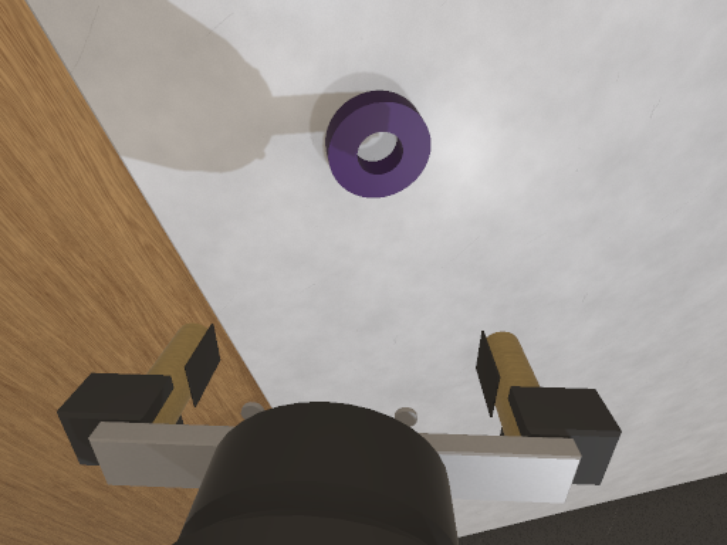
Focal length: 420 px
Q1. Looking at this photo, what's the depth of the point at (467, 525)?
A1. The range from the camera to the point at (467, 525) is 110.4 cm.

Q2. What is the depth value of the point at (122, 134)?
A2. Measured from the camera, the point at (122, 134) is 26.9 cm away.

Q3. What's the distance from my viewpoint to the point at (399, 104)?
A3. The range from the camera to the point at (399, 104) is 26.7 cm.

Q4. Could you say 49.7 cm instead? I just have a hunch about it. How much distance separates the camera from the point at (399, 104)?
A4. The camera is separated from the point at (399, 104) by 26.7 cm.

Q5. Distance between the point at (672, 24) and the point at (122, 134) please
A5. The 3D distance between the point at (672, 24) and the point at (122, 134) comes to 36.6 cm.

